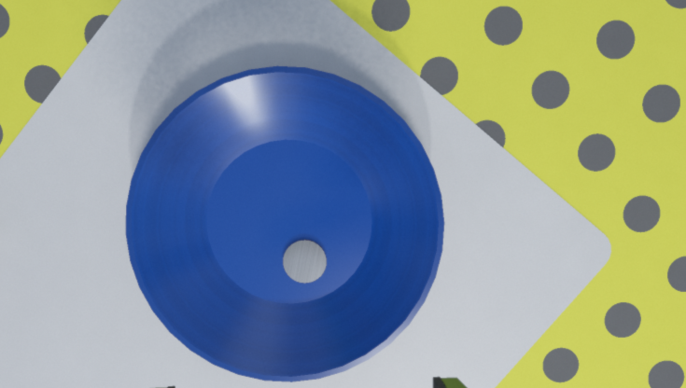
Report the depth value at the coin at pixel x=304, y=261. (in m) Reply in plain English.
About 0.257 m from the camera.
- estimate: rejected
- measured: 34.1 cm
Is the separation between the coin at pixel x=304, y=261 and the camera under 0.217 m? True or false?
False
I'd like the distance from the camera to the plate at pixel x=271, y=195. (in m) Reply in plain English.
Depth: 0.34 m.
